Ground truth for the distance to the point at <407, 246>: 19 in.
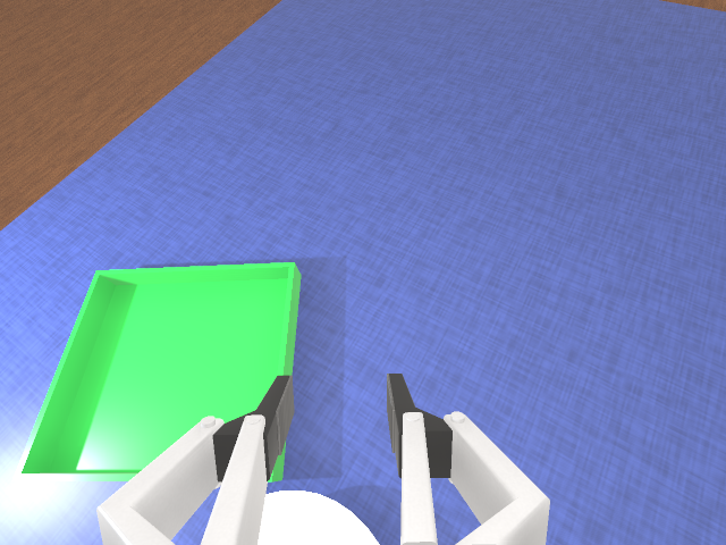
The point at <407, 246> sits 19 in from the camera.
